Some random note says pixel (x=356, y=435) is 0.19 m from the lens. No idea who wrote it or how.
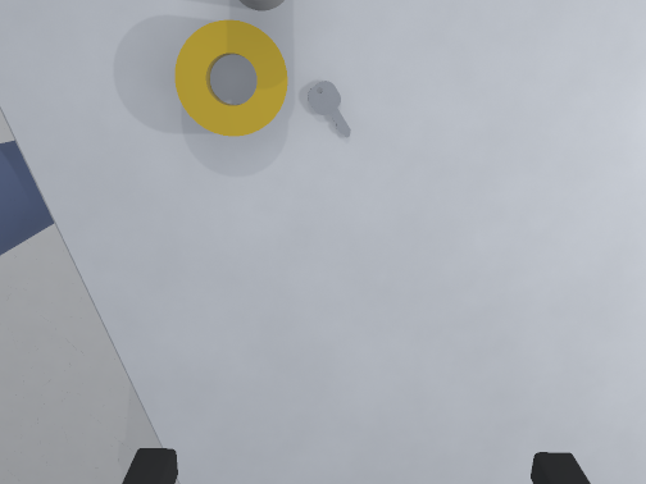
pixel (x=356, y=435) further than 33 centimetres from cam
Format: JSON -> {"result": true}
